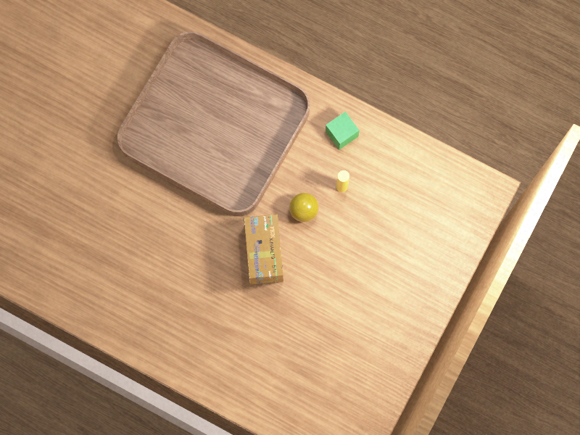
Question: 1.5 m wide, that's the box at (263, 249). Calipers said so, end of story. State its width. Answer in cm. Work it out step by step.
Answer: 1.5 m can't be right, so I'll go by the picture.
Depth ≈ 257.8 cm
Opposite edges: (246, 251), (279, 247)
Size in the image = √((279 - 246)² + (251 - 247)²) = 33 px
Focal length ≈ 1370 px
True size = depth × size in the image / focal length = 257.8 × 33 / 1370 = 6.2 cm
